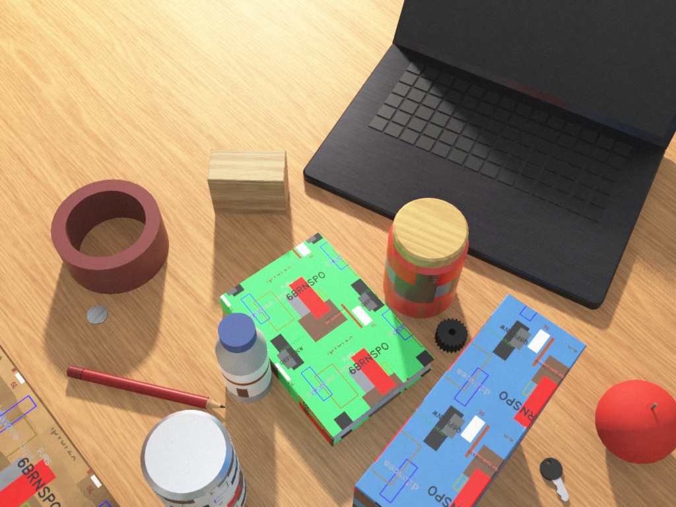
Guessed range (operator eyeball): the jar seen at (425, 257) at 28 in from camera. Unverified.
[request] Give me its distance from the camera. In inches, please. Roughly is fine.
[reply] Close to 26 in.
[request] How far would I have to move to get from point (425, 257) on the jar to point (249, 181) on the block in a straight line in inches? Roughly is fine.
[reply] Roughly 8 in.
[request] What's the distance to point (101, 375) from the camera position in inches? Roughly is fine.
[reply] Somewhere near 28 in.
